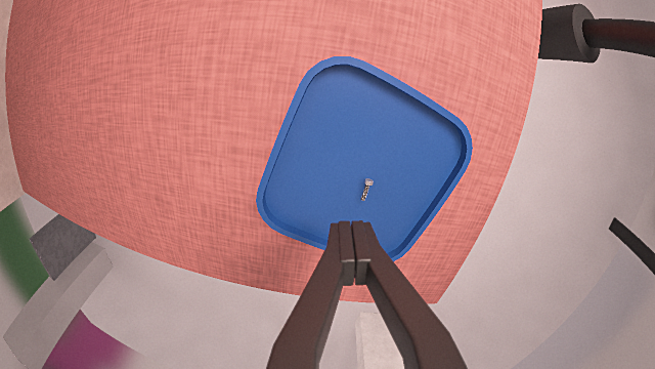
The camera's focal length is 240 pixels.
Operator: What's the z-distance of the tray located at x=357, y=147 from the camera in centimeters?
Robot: about 23.7 cm
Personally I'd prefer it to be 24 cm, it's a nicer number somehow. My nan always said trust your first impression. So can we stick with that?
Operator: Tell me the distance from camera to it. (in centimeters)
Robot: about 23.7 cm
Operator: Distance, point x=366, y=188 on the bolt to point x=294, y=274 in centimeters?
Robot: about 16.9 cm
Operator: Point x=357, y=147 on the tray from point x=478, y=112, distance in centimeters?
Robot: about 14.5 cm
